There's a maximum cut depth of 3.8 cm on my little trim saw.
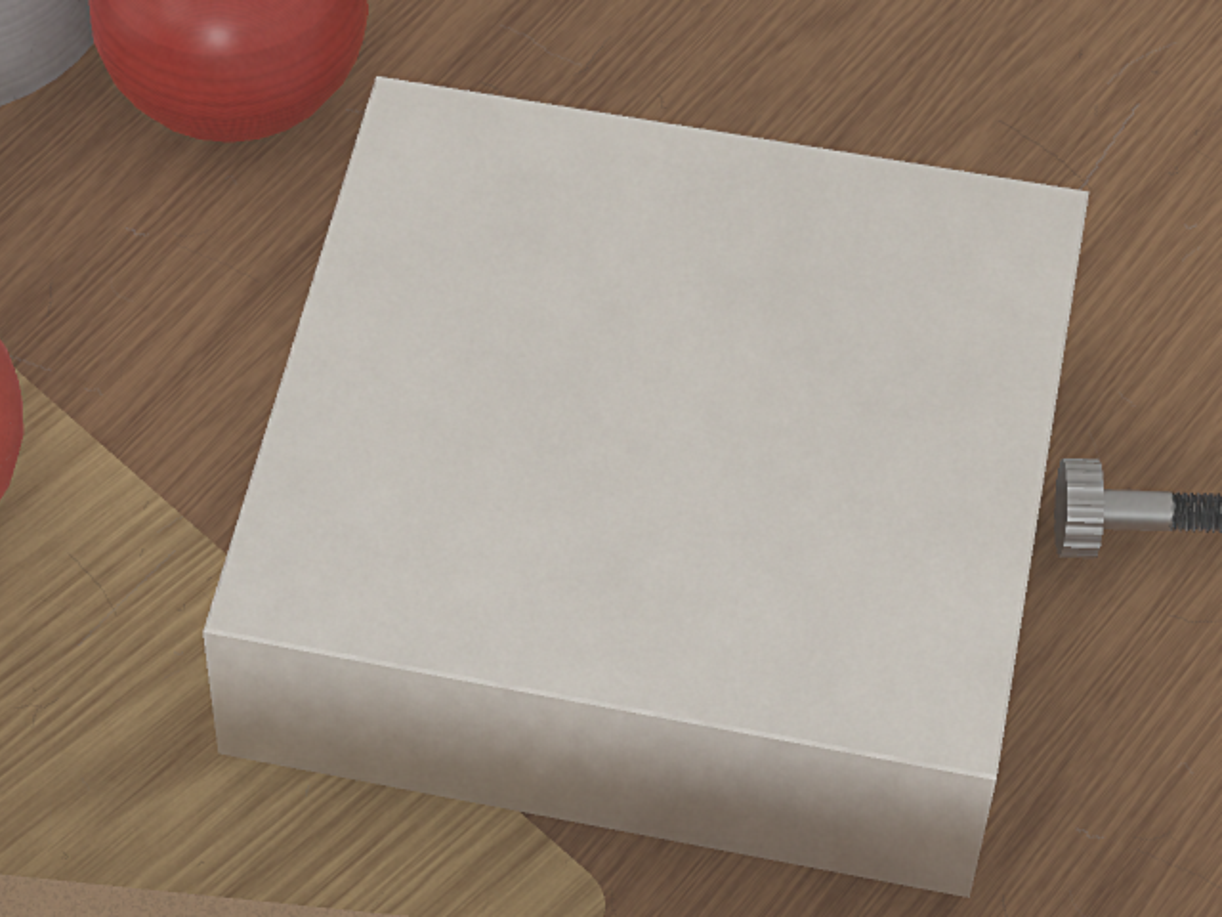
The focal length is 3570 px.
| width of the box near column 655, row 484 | 17.7 cm. |
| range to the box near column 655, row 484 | 81.6 cm. |
